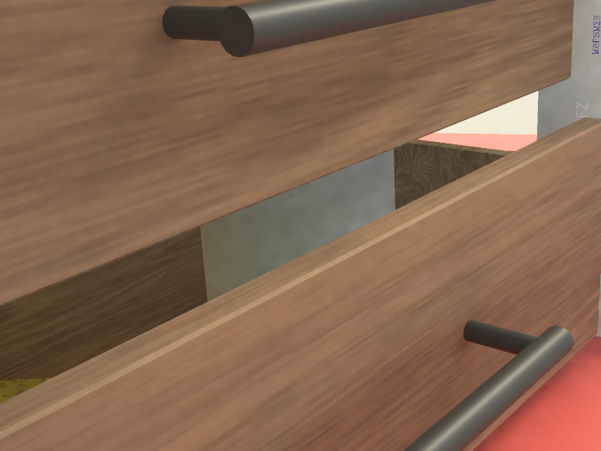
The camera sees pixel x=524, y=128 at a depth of 333.5 cm.
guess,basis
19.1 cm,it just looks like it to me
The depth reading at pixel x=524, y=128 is 333.5 cm.
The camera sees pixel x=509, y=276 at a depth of 34.3 cm.
